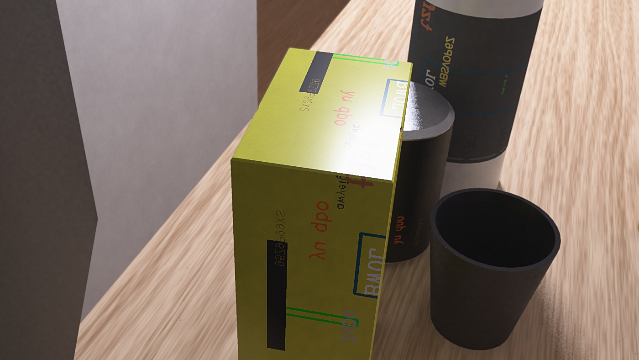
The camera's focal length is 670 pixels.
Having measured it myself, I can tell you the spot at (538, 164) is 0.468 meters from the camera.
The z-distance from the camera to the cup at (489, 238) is 0.346 meters.
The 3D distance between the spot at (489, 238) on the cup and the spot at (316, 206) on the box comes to 0.168 meters.
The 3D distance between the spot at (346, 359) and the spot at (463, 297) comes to 0.086 meters.
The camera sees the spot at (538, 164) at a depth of 0.468 meters.
